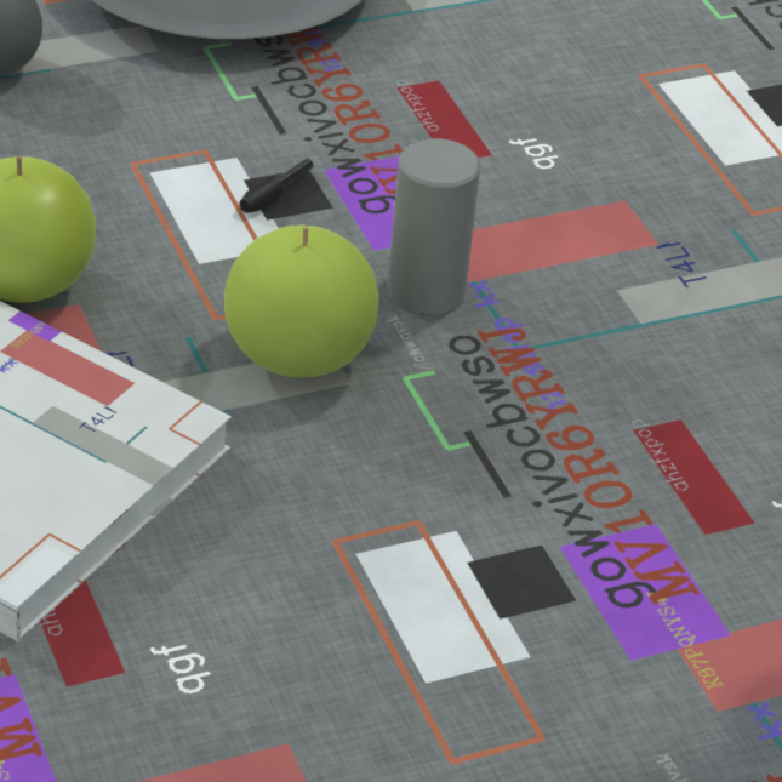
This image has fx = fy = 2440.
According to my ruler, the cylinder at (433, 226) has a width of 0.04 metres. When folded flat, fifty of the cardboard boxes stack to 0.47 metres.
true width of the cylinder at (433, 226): 0.04 metres
